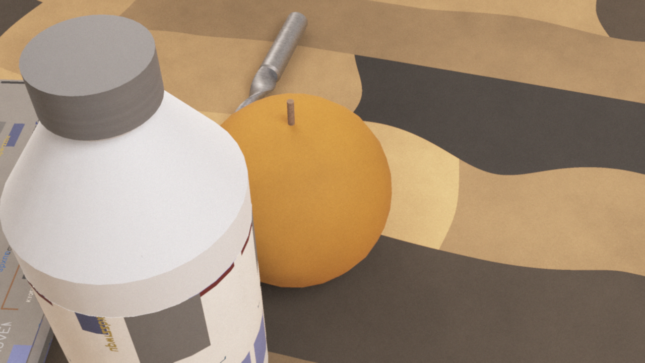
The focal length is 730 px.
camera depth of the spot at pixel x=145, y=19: 42.1 centimetres
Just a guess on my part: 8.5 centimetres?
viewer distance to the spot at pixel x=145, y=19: 42.1 centimetres
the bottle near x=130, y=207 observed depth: 17.2 centimetres
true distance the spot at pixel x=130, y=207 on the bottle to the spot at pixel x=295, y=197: 8.3 centimetres
